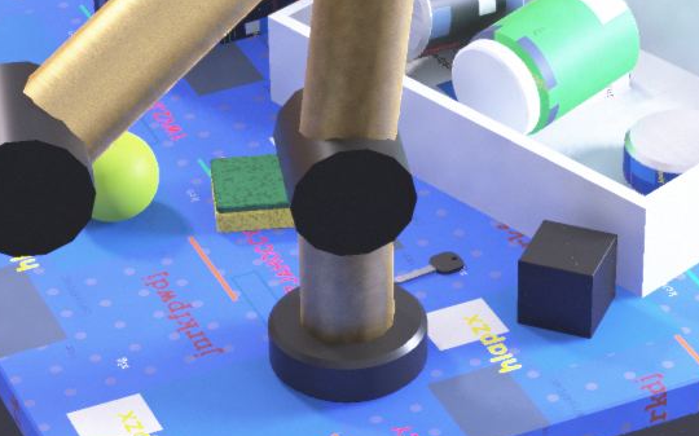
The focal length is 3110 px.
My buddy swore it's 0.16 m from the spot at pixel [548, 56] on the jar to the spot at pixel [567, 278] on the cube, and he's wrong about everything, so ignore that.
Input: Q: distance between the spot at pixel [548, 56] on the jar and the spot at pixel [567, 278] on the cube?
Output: 0.22 m.
